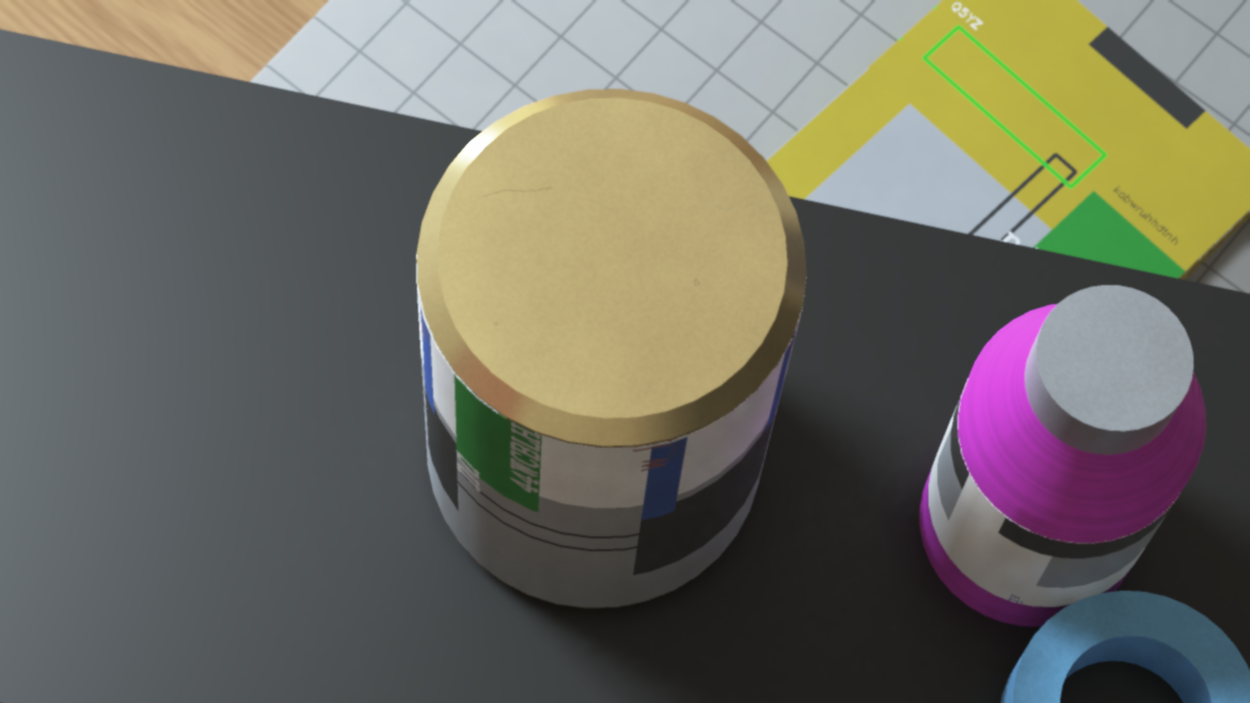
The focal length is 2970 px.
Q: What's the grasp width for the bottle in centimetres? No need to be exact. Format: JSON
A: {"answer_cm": 5}
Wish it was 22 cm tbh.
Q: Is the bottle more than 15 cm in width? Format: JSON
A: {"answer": false}
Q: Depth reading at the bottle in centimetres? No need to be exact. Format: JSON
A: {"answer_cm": 58}
